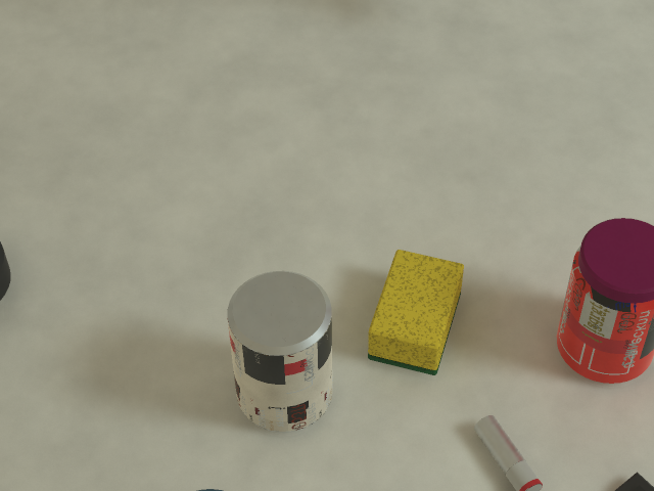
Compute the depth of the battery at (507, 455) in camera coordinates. about 0.928 meters
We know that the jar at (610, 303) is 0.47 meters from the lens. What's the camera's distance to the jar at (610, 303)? 0.47 meters
